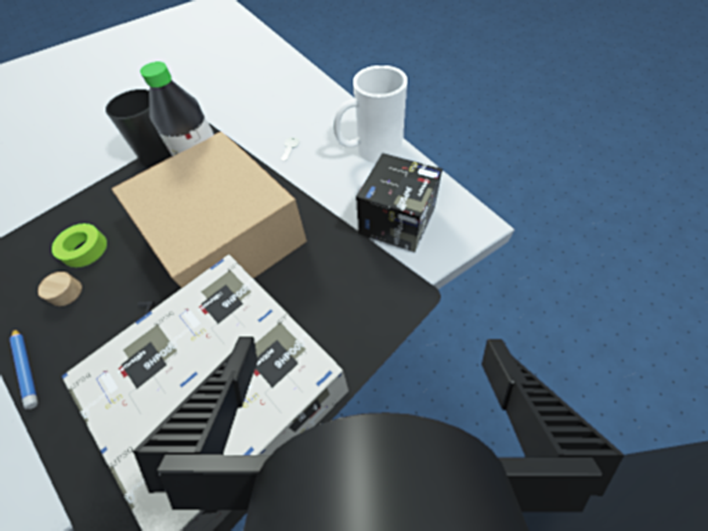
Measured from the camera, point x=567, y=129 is 149 centimeters away.
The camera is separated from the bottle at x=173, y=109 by 42 centimeters.
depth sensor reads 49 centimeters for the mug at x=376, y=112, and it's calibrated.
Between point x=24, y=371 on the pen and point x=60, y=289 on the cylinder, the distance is 10 centimeters.
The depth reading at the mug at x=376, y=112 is 49 centimeters.
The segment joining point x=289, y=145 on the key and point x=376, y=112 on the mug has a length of 17 centimeters.
